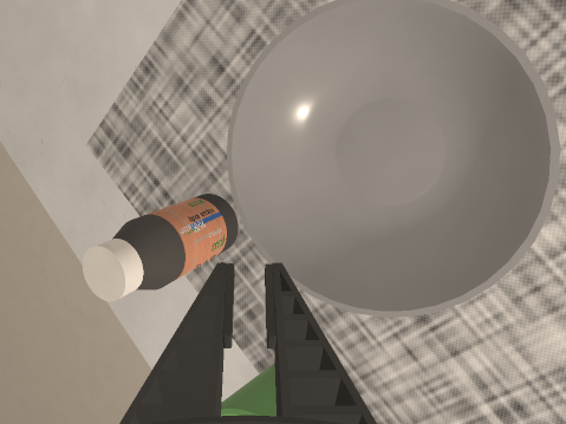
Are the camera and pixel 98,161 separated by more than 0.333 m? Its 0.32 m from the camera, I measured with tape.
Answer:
No
